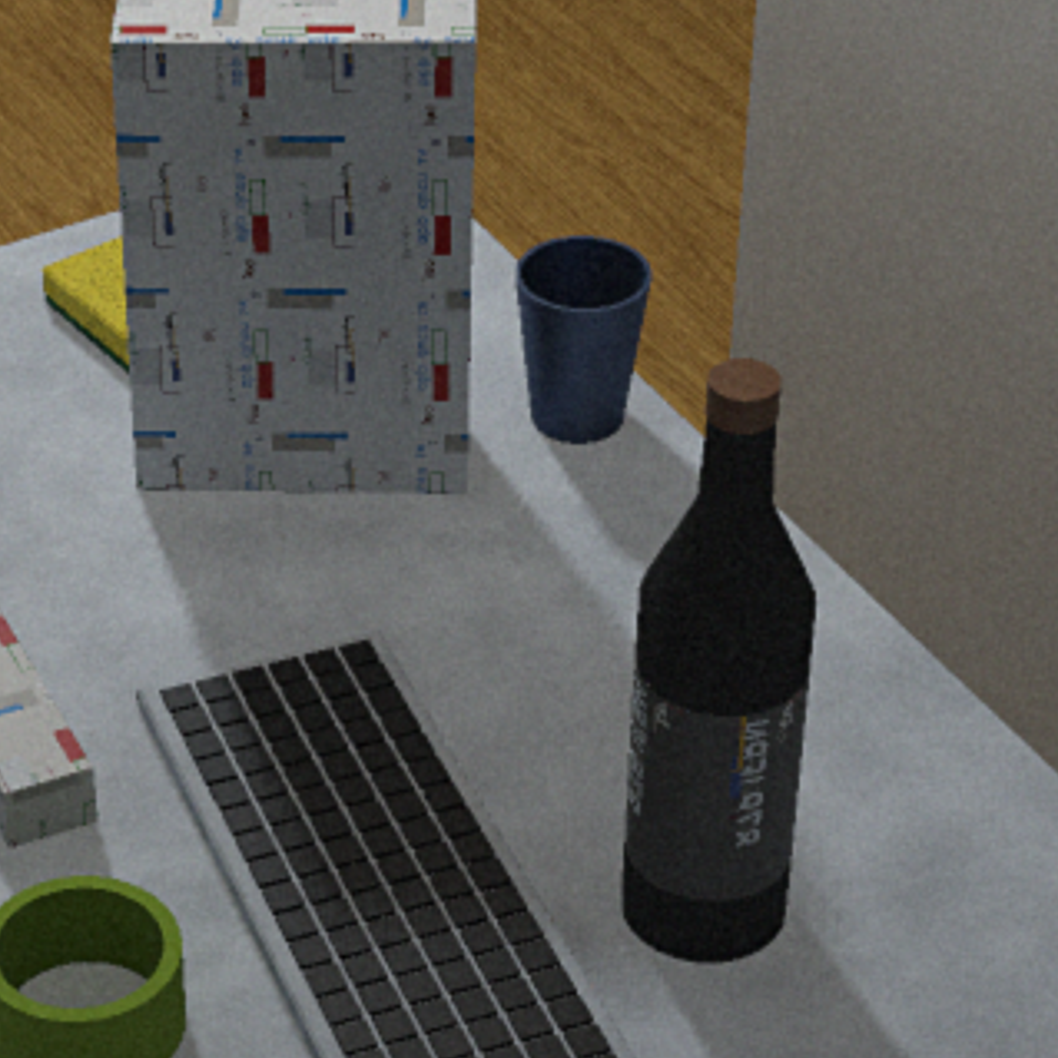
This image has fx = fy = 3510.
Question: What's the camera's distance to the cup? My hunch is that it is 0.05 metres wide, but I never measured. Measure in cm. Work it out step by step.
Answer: Physical size ≈ 6.1 cm
Edge pixels: (522, 339), (638, 339)
Size in the image = 638 − 522 = 116 px
Depth = focal length × physical size ÷ size in the image = 3510 × 6.1 ÷ 116 = 184.6 cm
